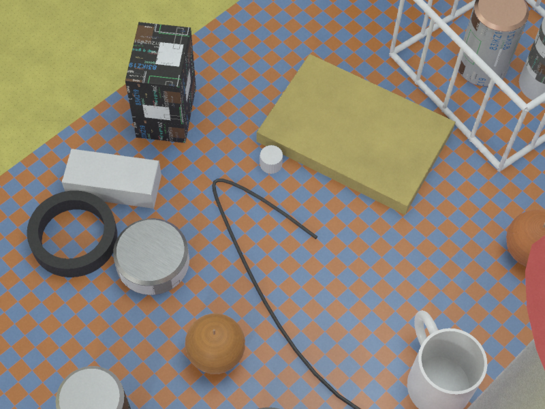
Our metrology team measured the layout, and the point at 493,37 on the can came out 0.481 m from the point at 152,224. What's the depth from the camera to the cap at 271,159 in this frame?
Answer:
roughly 1.245 m
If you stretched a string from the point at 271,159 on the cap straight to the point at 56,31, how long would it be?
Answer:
roughly 1.22 m
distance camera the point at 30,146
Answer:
roughly 2.156 m
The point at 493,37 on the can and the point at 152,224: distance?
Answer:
0.481 m
